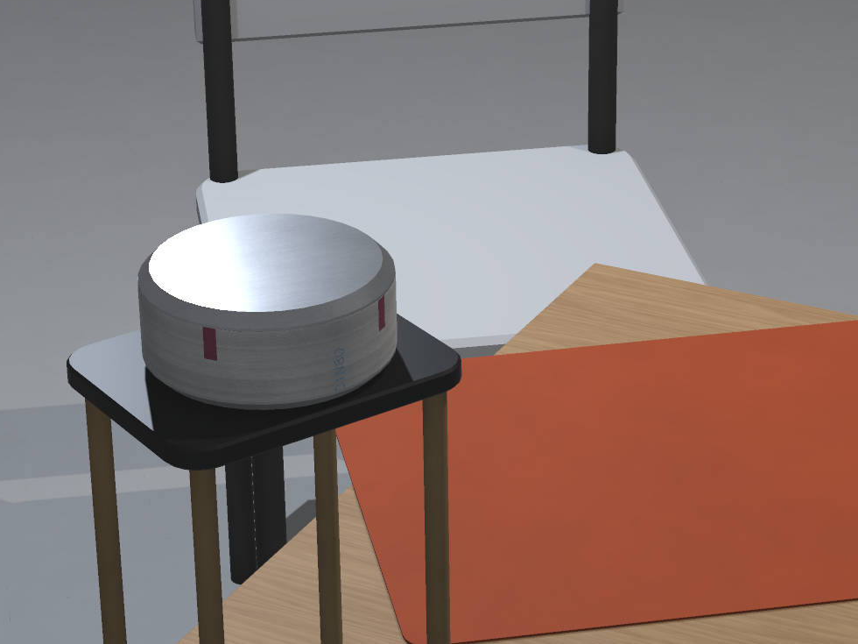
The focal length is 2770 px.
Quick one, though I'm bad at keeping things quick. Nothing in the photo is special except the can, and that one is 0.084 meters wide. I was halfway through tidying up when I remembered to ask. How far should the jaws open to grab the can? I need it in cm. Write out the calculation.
Physical size = 8.4 cm (from the question)
So the width is 8.4 cm.
